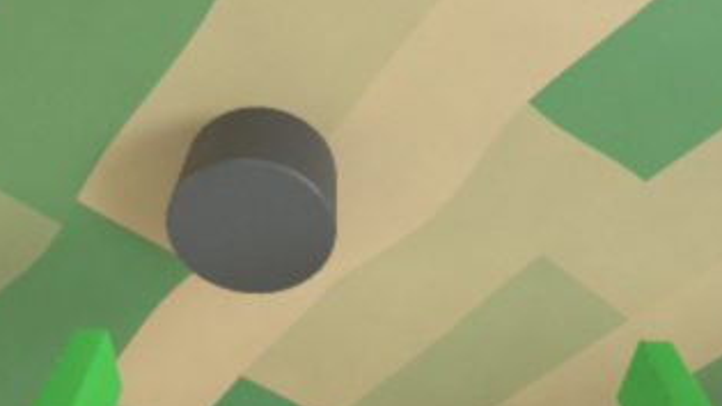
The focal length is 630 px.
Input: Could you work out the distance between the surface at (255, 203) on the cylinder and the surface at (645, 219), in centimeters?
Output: 11.9
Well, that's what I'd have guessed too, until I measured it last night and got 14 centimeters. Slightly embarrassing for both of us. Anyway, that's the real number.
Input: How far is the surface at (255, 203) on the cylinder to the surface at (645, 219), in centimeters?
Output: 14
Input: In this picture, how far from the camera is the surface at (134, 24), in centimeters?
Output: 18.1
